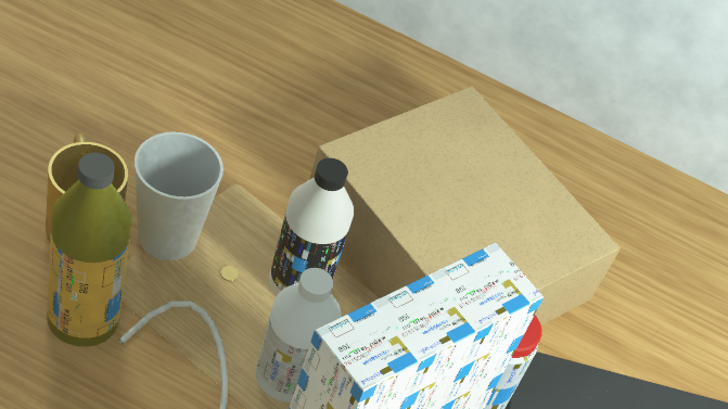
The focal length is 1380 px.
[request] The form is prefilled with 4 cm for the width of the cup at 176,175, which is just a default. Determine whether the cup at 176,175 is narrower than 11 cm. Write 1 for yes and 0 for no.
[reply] 1
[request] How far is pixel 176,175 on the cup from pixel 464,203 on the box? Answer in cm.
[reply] 30
